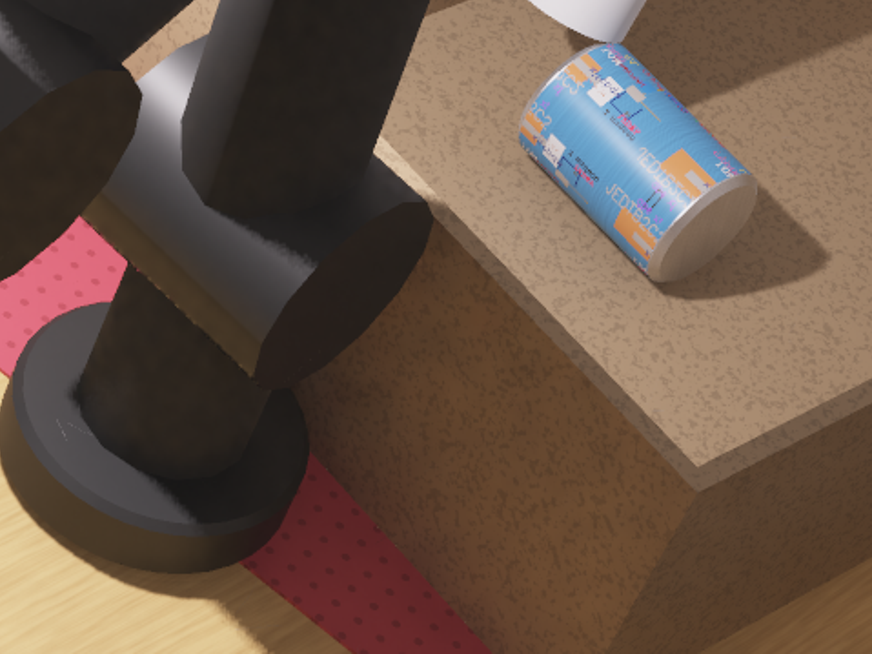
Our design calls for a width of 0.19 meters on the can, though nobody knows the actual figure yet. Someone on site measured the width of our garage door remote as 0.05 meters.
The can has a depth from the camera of 2.1 meters.
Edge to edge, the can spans 0.07 meters.
